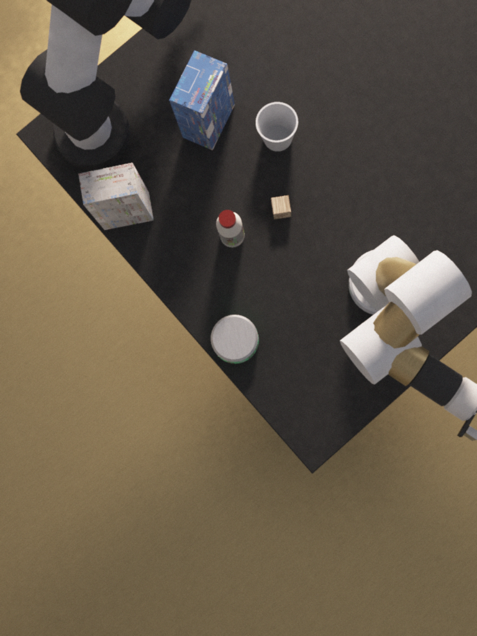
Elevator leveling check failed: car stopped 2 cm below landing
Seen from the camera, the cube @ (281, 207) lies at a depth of 159 cm.
